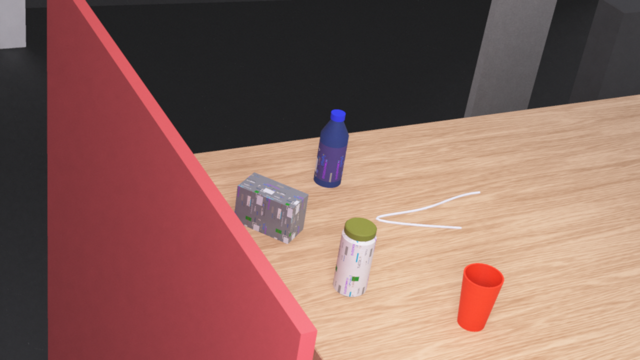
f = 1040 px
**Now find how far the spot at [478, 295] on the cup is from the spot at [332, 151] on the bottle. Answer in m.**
About 0.5 meters.

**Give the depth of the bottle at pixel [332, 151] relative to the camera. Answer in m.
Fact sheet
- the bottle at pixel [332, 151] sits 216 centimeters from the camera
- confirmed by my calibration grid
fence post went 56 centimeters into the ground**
2.16 meters.

